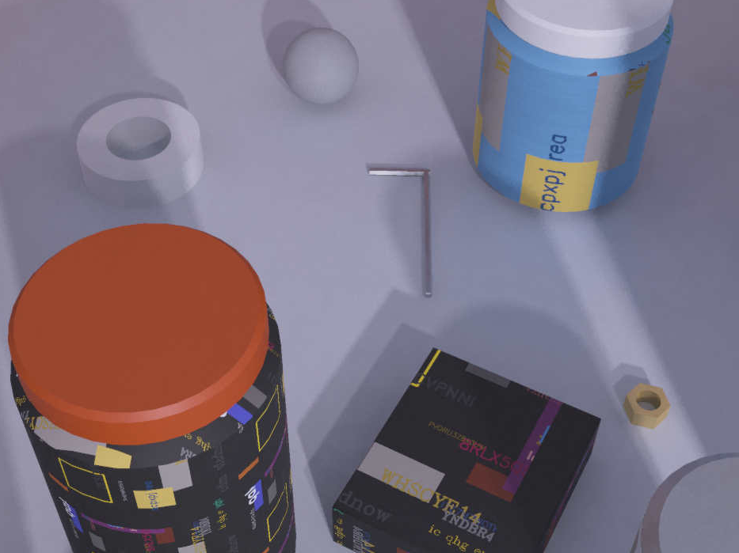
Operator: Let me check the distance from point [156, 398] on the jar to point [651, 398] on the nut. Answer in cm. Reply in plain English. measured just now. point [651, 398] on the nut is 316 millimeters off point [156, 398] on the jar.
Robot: Straight-line distance, point [156, 398] on the jar to point [651, 398] on the nut: 31.6 cm.
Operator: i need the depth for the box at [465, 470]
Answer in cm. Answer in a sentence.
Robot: The camera is separated from the box at [465, 470] by 56.1 cm.
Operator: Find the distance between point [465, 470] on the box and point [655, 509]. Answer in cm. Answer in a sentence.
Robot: From point [465, 470] on the box to point [655, 509] it is 15.6 cm.
